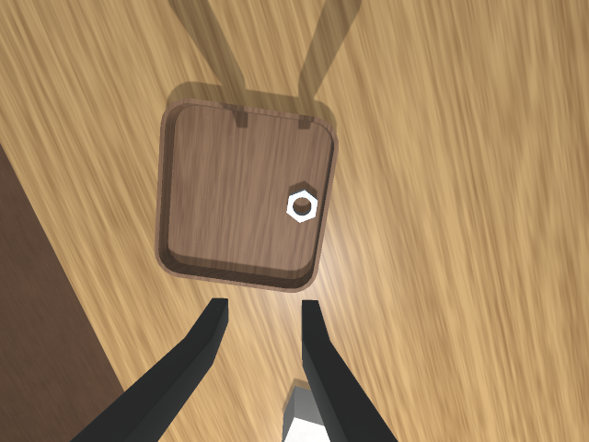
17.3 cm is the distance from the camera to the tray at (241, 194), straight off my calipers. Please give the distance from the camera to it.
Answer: 17.3 cm.
